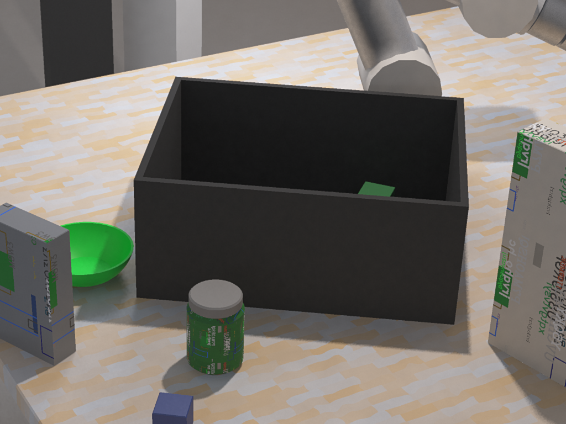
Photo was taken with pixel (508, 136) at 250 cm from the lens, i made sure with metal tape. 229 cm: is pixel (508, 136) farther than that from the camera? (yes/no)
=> yes
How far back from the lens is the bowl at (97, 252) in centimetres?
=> 208 cm
